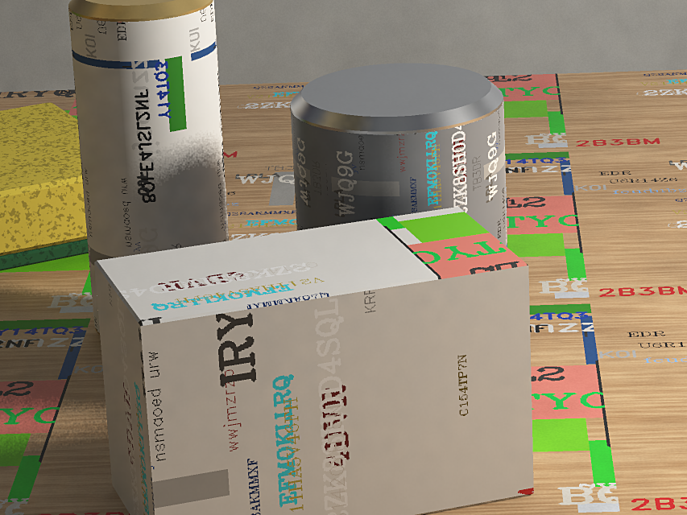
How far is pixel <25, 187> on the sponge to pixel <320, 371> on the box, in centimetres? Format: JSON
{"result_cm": 29.4}
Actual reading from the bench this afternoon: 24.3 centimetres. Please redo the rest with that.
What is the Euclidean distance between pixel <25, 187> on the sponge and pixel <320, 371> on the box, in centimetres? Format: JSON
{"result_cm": 24.3}
